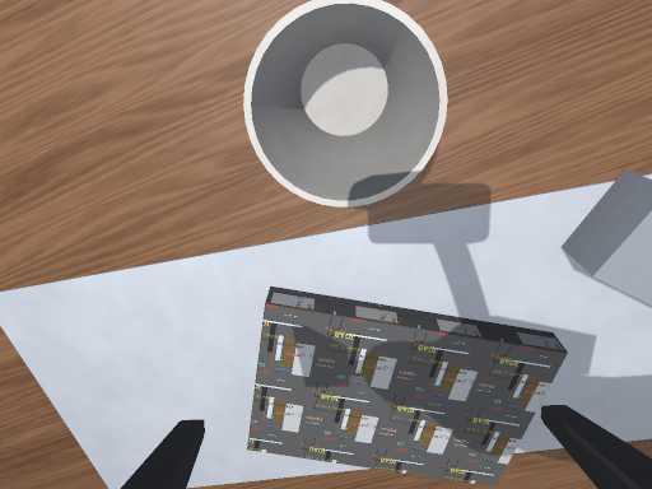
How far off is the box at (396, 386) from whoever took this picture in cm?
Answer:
30.7 cm.
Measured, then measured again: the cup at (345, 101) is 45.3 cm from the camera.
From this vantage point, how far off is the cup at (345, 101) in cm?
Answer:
45.3 cm.
